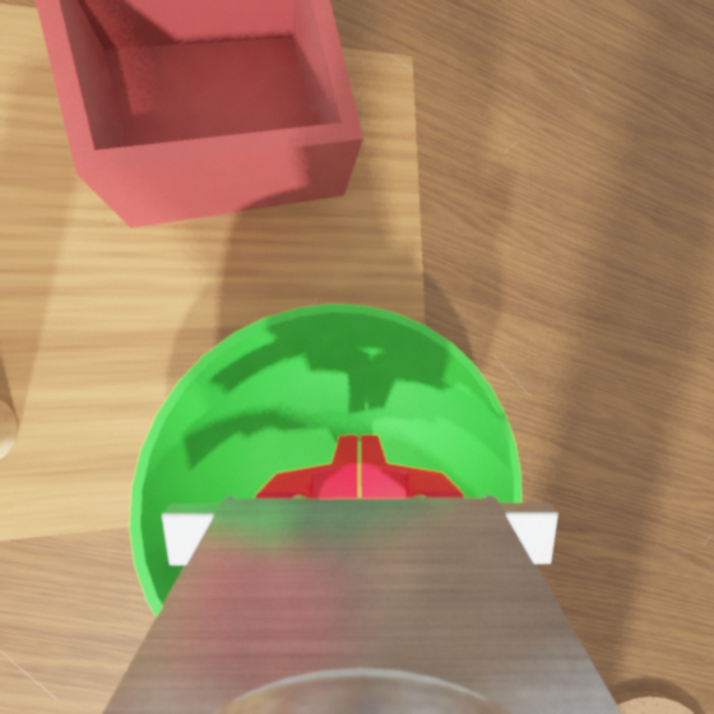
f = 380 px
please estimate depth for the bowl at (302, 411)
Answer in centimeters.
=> 17.2 centimetres.
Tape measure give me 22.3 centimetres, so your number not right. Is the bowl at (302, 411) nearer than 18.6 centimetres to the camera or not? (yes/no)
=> No.
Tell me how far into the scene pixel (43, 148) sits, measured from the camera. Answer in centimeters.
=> 21 centimetres.
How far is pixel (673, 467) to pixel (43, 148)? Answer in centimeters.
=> 44.9 centimetres.
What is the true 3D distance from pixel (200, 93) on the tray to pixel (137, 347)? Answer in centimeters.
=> 15.2 centimetres.
